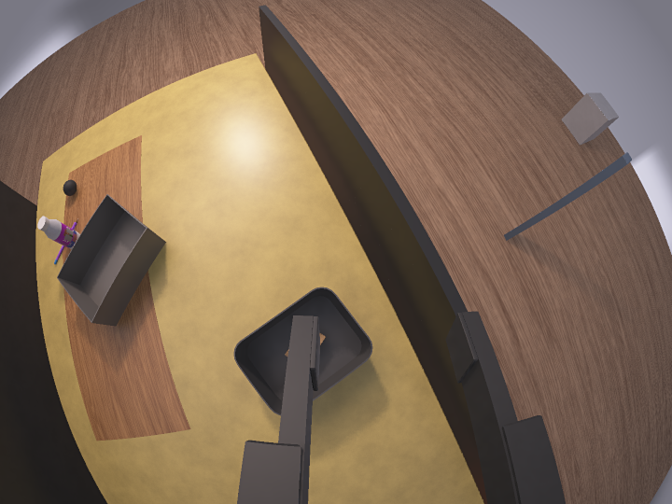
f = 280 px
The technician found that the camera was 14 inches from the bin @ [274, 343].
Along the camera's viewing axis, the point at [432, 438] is 13 inches out.
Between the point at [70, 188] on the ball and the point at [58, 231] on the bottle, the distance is 5 inches.
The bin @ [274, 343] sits 14 inches from the camera.
